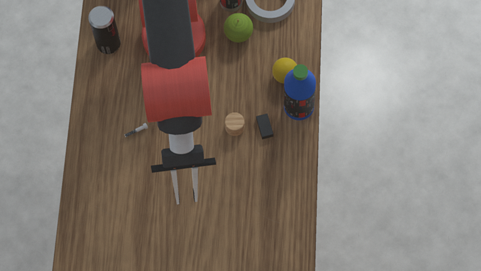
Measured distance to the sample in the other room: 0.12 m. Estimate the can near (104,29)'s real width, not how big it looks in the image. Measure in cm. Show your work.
Distance from the camera ~ 258.9 cm
Opposite edges: (93, 33), (116, 26)
Size in pixels = sqrt((116 - 93)**2 + (33 - 26)**2) = 24 px
Focal length ~ 1230 px
Actual size = distance from the camera * size in pixels / focal length = 258.9 * 24 / 1230 = 5.1 cm
